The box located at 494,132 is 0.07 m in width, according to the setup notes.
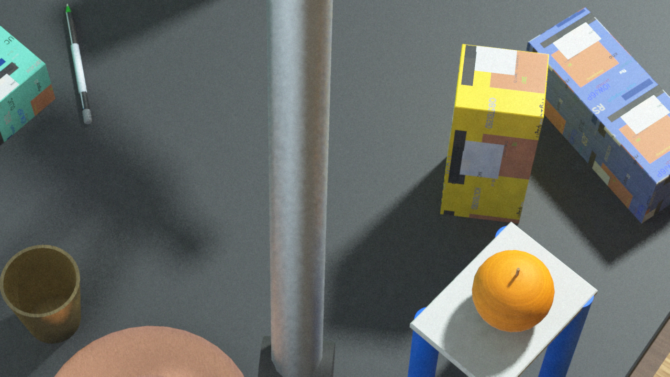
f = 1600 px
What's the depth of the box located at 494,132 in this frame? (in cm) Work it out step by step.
True span = 7.0 cm (as stated)
Endpoints: (450, 128), (538, 139)
Span in pixels = √((538 − 450)² + (139 − 128)²) = 89 px
Depth = focal length × true span / span in pixels = 1600 × 7.0 / 89 = 125.8 cm
